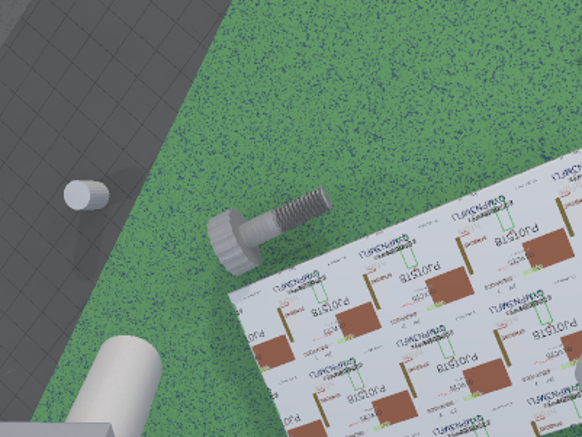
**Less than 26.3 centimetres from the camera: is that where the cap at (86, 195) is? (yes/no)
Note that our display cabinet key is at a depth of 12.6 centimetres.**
No.

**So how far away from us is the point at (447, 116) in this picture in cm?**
Somewhere near 32.8 centimetres.

